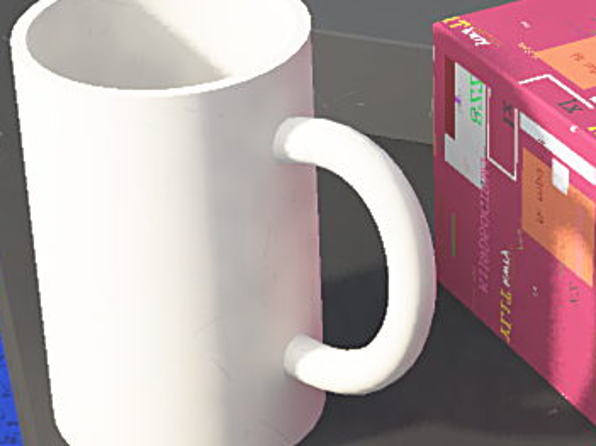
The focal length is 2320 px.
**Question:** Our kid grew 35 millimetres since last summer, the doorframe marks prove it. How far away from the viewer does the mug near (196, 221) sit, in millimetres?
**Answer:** 498

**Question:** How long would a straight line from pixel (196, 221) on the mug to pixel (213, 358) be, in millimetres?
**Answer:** 36

